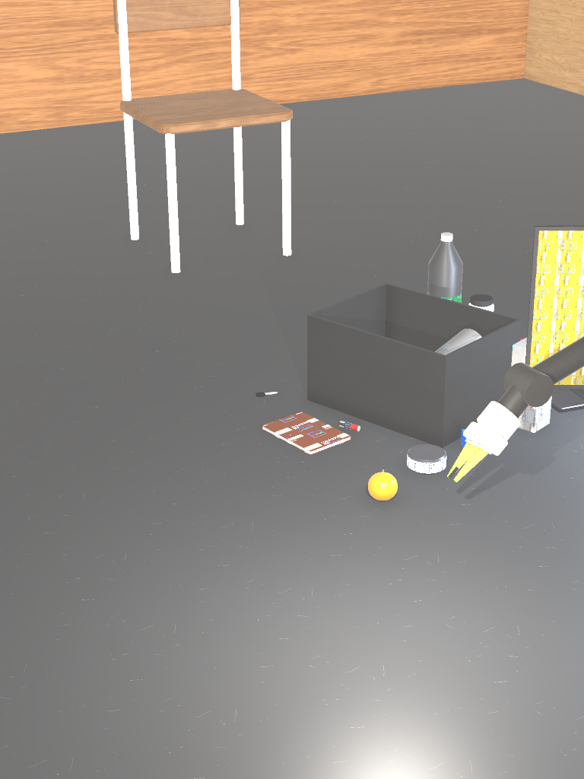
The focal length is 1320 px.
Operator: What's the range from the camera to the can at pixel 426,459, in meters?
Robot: 2.83
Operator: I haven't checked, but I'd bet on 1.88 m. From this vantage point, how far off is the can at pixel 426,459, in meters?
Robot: 2.83
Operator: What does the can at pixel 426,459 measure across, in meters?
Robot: 0.08
